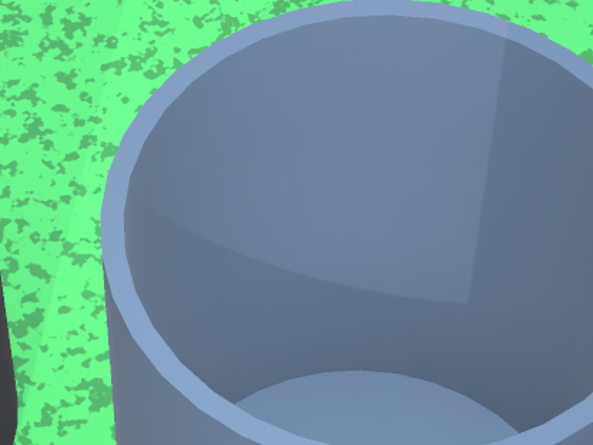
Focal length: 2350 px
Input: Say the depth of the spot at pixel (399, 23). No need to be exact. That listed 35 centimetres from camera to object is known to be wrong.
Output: 32 centimetres.
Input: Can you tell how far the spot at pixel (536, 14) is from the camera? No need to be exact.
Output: 45 centimetres.
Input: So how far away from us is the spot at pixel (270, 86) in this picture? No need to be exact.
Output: 33 centimetres.
